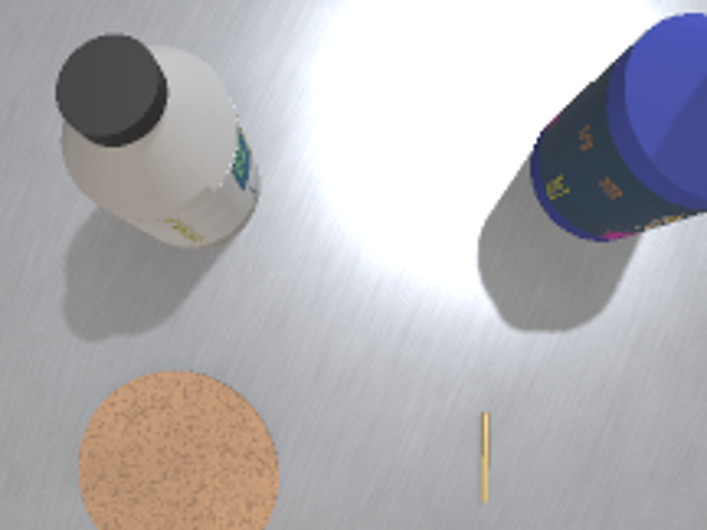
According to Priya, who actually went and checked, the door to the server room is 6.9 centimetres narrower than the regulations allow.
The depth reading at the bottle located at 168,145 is 22.2 centimetres.
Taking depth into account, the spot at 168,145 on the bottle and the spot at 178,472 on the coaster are 17.4 centimetres apart.
